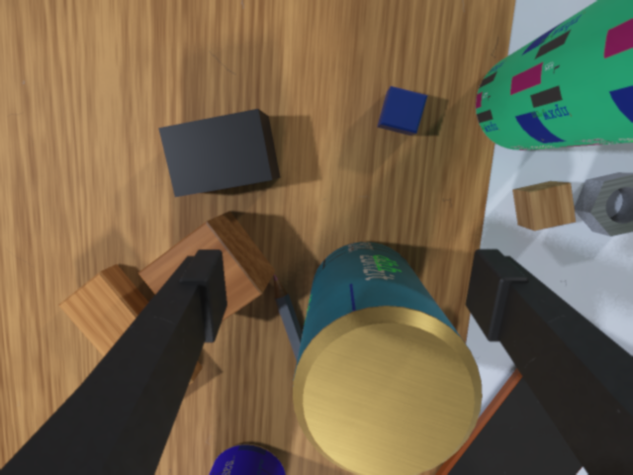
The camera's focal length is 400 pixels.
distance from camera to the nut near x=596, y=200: 22 centimeters
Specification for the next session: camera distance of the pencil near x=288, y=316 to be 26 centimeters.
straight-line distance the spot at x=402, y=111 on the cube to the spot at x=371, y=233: 7 centimeters
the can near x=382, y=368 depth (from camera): 13 centimeters
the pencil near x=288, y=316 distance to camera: 25 centimeters
